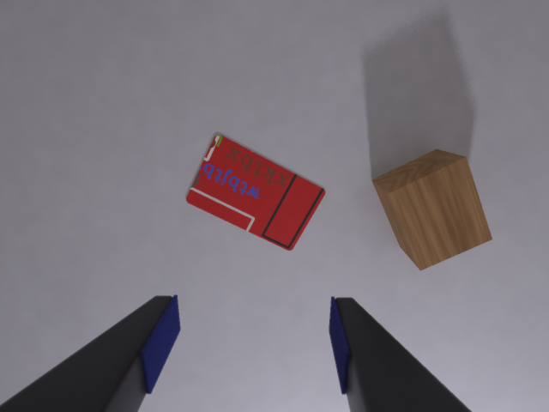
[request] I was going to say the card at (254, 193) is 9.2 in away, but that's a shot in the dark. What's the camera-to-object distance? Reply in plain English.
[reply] The range from the camera to the card at (254, 193) is 8.7 in.
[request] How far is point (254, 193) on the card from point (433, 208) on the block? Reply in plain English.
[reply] Measured in 3D, the distance from point (254, 193) on the card to point (433, 208) on the block is 4.6 in.
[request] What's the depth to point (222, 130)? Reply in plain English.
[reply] The range from the camera to point (222, 130) is 8.3 in.
